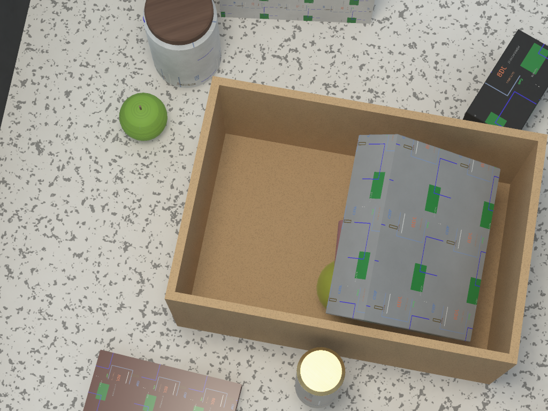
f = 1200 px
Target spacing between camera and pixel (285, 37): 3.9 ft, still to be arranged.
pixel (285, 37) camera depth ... 5.1 ft
